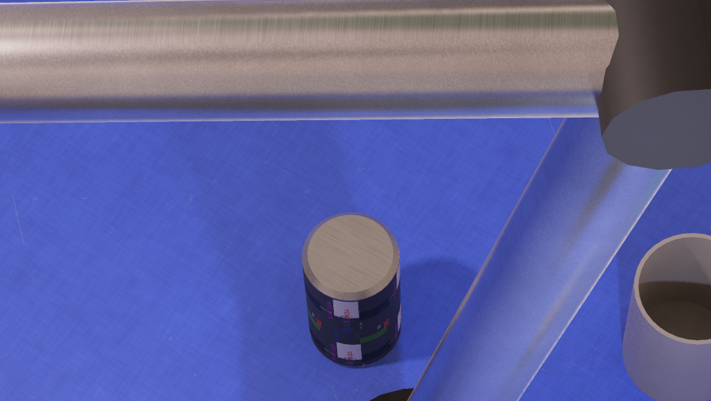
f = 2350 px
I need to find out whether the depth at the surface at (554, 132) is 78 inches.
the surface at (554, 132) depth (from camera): 69.3 inches
